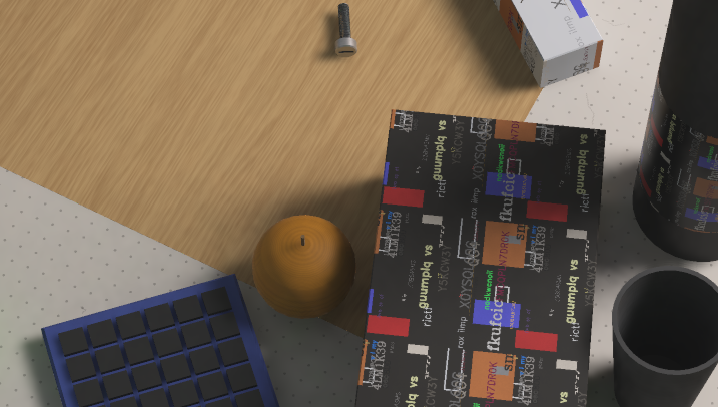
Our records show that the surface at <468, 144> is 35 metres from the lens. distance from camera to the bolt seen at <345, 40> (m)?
approx. 1.64 metres

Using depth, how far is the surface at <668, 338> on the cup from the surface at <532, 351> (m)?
approx. 0.12 metres

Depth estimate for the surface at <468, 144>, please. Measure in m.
35 metres can't be right. It looks like about 1.52 metres.

